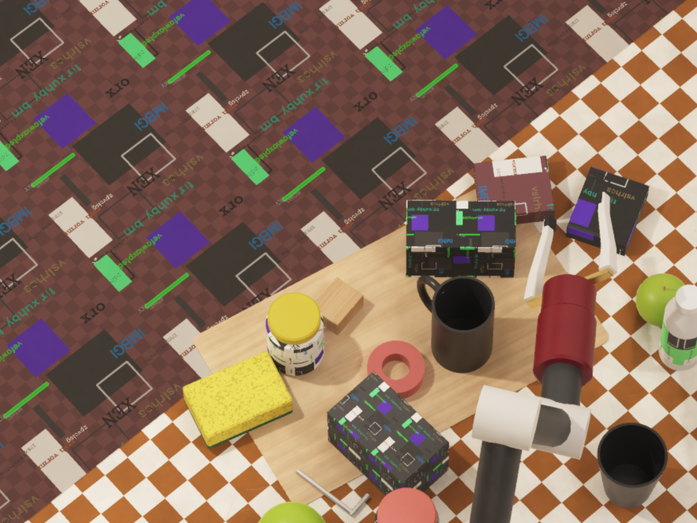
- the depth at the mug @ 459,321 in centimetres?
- It's about 412 cm away.
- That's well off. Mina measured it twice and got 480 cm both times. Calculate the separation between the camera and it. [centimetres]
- The camera is 480 cm from the mug @ 459,321.
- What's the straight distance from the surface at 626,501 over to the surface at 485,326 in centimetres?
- Straight line: 29 cm.
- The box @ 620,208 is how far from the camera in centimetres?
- The depth is 484 cm.
